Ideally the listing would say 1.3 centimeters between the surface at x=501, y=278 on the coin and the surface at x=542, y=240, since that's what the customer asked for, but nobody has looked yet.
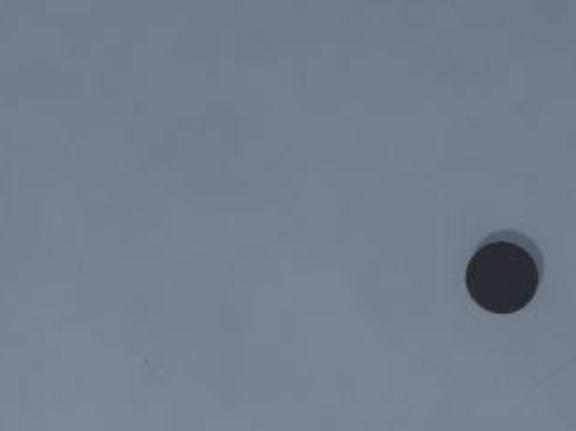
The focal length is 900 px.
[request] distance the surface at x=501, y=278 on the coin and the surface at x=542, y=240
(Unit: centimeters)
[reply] They're about 1.6 centimeters apart.
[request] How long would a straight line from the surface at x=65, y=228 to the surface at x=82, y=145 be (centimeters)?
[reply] approx 2.7 centimeters
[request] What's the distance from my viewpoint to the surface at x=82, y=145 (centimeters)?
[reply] The camera is 28.9 centimeters from the surface at x=82, y=145.
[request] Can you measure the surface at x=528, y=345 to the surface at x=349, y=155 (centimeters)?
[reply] approx 7.4 centimeters
